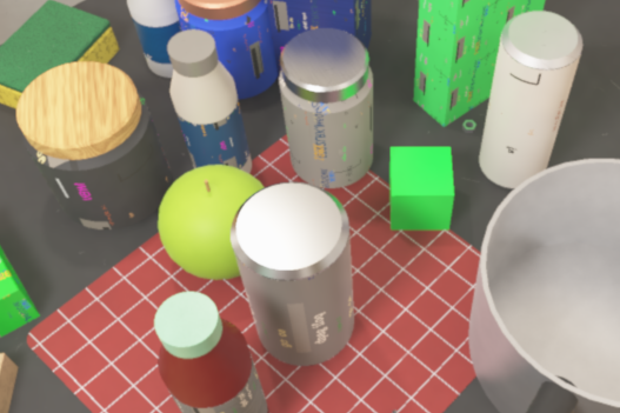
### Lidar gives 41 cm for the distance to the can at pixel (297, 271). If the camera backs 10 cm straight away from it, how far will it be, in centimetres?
51 cm

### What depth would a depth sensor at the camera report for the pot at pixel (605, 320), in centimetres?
53.2 cm

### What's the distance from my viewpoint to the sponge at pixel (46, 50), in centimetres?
60.7 cm

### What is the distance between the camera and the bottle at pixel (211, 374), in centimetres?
38.7 cm

